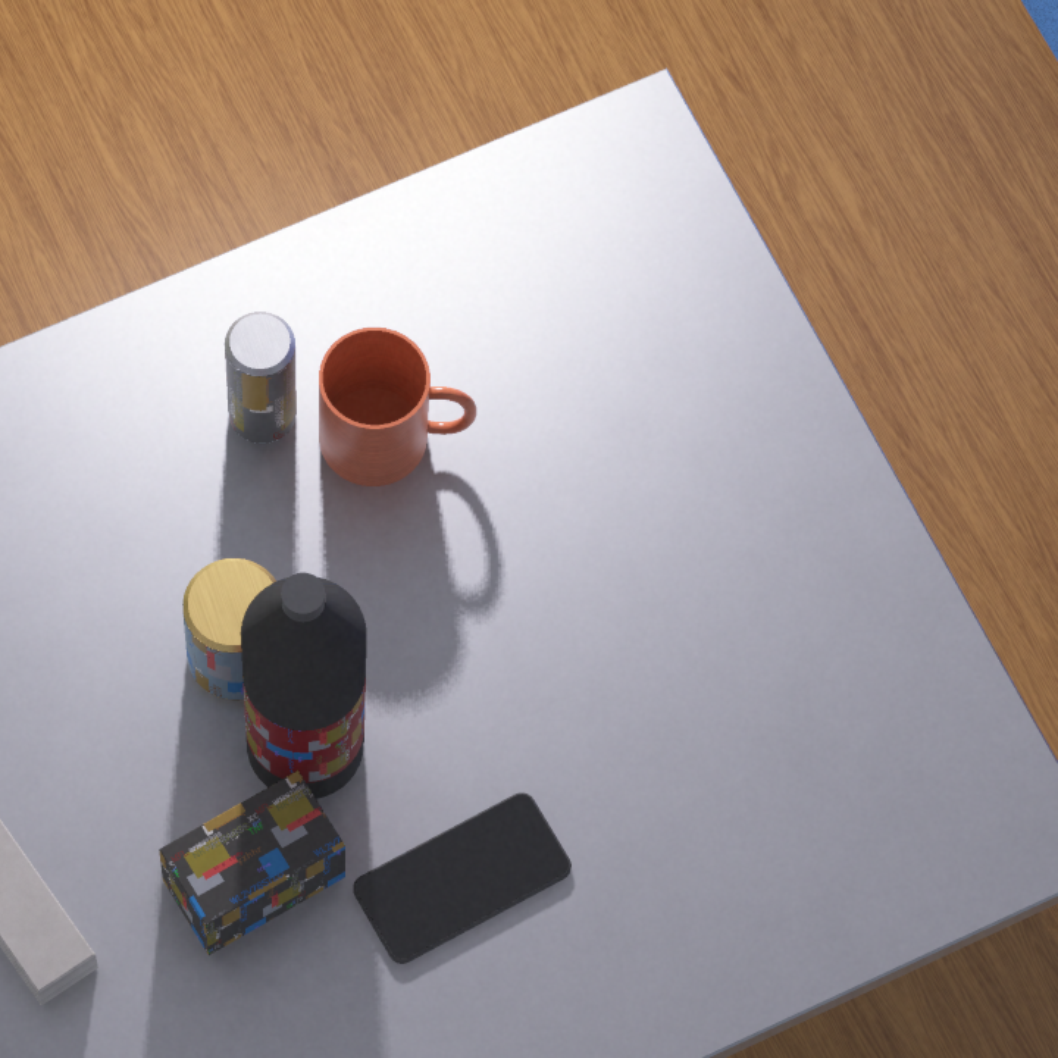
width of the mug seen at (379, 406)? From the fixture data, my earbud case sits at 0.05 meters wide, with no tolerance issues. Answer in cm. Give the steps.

Depth ≈ 308.1 cm
Opposite edges: (326, 459), (425, 360)
Span in pixels = √((425 - 326)² + (459 - 360)²) = 140 px
Focal length ≈ 4060 px
Actual span = depth · span in pixels / focal length = 308.1 · 140 / 4060 = 10.6 cm
